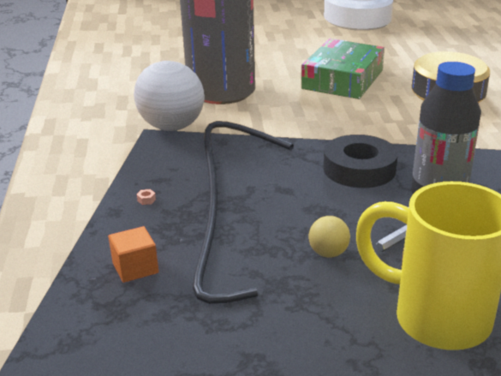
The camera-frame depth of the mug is 440 millimeters.
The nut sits 603 millimeters from the camera.
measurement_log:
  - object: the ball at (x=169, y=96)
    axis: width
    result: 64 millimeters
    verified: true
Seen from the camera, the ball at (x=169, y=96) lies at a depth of 673 millimeters.
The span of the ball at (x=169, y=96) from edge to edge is 64 millimeters.
